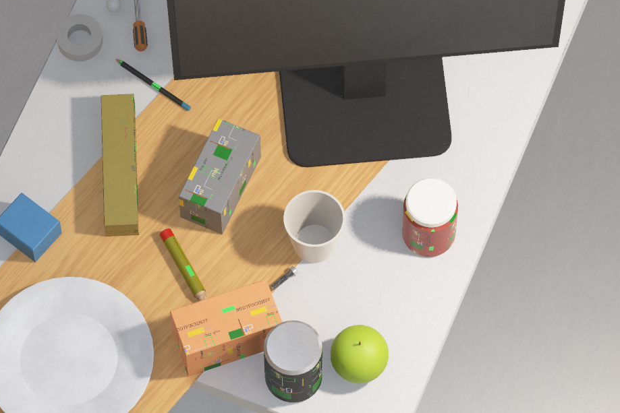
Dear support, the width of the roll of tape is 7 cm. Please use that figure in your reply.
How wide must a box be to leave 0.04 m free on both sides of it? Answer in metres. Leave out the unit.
0.15
